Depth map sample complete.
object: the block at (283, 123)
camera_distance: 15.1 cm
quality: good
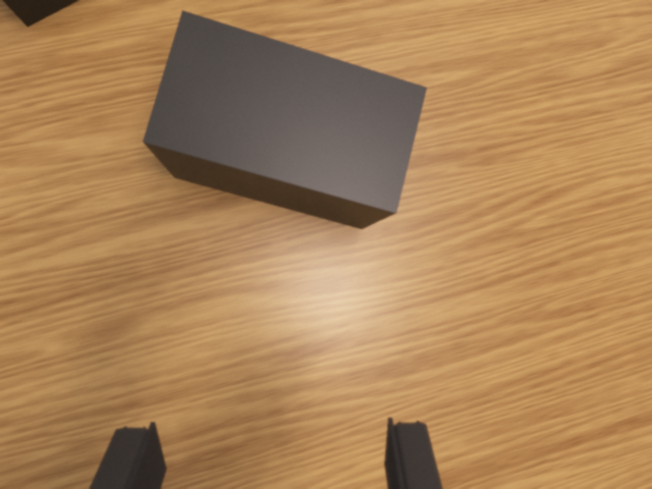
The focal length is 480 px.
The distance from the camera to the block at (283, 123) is 15.1 cm.
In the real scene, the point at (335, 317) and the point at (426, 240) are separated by 5.3 cm, point to point.
